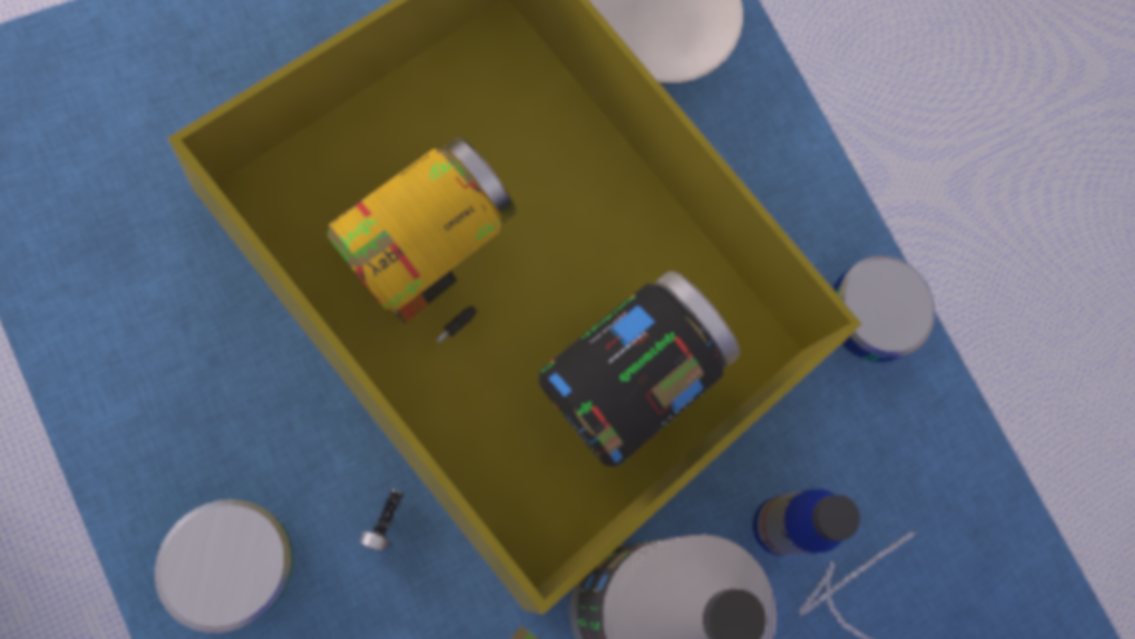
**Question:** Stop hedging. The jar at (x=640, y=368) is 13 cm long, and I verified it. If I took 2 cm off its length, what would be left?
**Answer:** 11 cm

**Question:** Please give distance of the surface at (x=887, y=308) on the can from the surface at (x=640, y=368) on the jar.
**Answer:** 28.1 cm

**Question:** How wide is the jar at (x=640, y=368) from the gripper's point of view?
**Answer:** 8.7 cm

